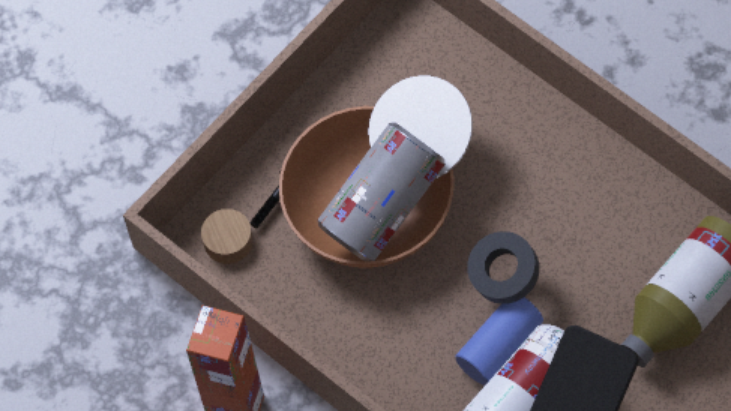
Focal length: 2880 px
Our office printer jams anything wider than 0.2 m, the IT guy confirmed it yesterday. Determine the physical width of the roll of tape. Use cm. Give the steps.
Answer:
Depth ≈ 269.6 cm
Edge pixels: (478, 241), (528, 291)
Span in pixels = √((528 − 478)² + (291 − 241)²) = 71 px
True span = depth × span in pixels ÷ focal length = 269.6 × 71 ÷ 2880 = 6.6 cm
